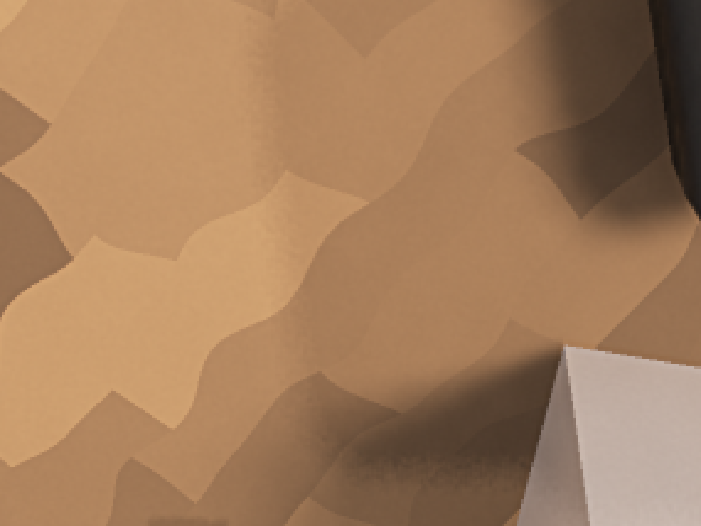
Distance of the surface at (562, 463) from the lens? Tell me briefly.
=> 0.125 m or so.
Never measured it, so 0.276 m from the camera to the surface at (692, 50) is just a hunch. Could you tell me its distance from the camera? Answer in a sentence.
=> It's about 0.106 m away.
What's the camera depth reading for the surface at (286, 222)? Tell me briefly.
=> 0.13 m or so.
